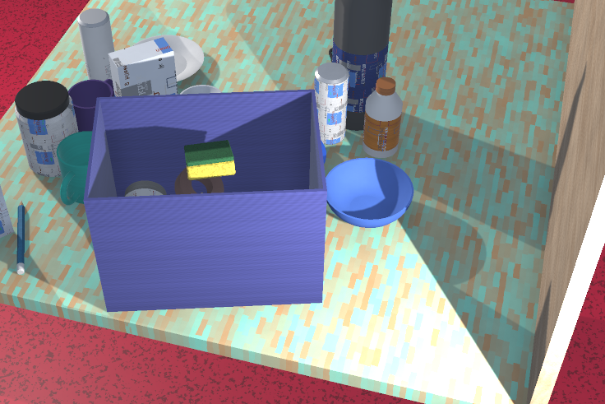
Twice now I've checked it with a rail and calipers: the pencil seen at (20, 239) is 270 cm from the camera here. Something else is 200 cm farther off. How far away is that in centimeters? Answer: 470
